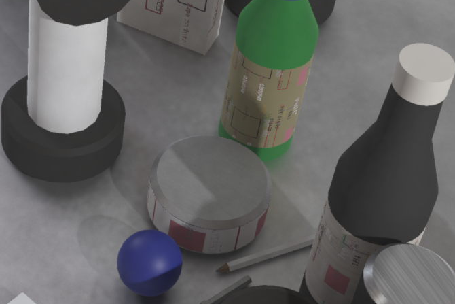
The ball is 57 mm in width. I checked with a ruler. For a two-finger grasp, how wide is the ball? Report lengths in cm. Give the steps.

True size ≈ 5.7 cm (your figure)
There's nothing to calculate: the width is 5.7 cm.
